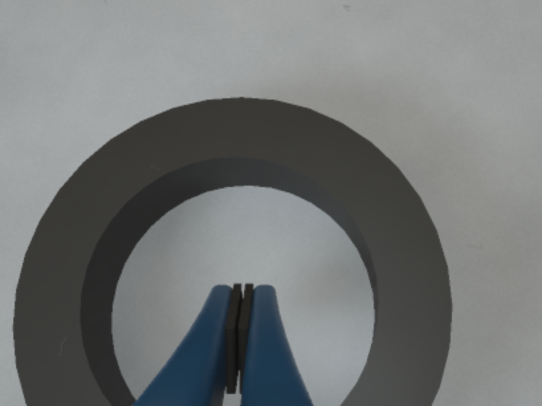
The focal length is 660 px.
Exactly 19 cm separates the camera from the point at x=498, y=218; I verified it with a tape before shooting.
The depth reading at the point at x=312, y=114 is 18 cm.
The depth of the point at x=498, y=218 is 19 cm.
